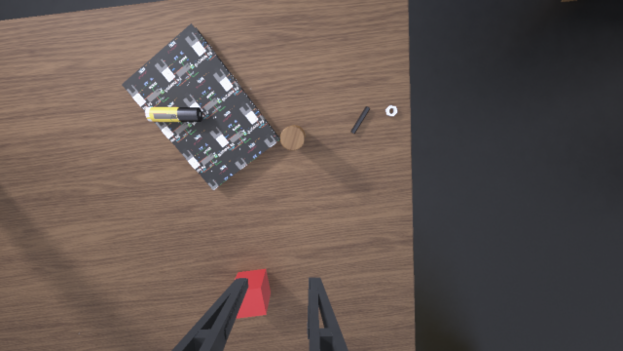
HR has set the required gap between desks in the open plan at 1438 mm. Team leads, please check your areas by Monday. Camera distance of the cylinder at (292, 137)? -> Approximately 284 mm
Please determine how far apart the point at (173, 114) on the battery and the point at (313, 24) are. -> Approximately 215 mm
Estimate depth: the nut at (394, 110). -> Approximately 336 mm
